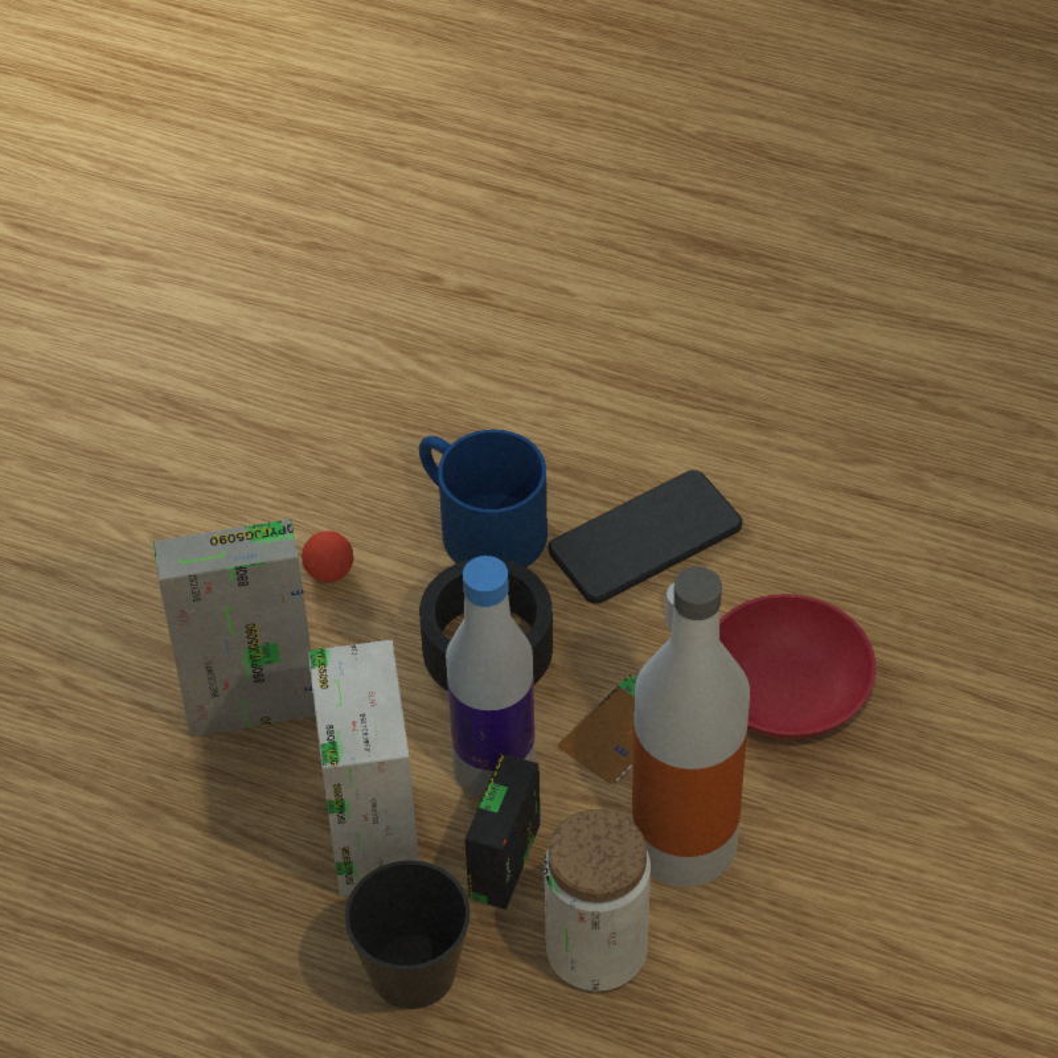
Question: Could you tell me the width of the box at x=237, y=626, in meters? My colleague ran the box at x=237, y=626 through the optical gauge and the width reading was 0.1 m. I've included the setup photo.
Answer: 0.1 m wide.

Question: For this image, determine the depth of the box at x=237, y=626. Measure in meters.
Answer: That's 1.99 m.

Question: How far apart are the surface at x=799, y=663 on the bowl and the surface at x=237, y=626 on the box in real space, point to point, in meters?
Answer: It comes to 0.45 m.

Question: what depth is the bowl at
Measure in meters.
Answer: Depth: 2.12 m.

